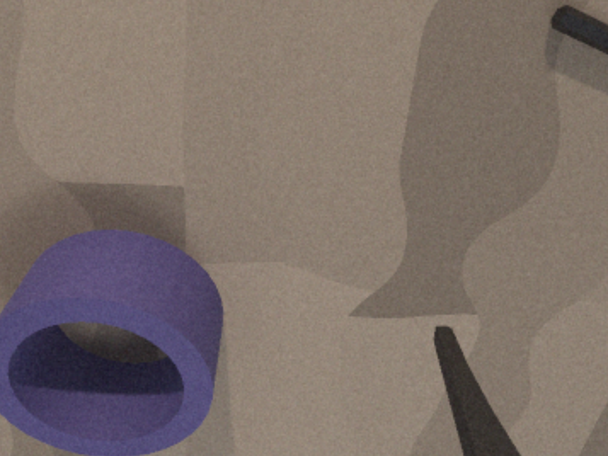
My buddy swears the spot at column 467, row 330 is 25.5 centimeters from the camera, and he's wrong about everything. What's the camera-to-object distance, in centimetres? 29.3 centimeters
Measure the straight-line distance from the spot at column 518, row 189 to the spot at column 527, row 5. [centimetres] 8.1 centimeters
